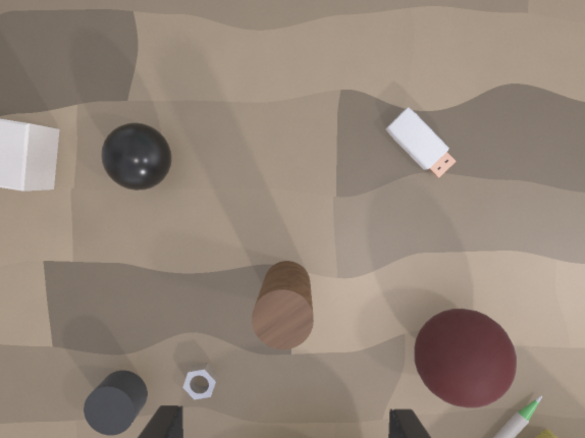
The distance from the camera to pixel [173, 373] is 0.299 m.
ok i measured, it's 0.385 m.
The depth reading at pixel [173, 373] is 0.385 m.
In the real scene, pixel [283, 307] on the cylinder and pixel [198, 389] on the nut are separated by 0.155 m, point to point.
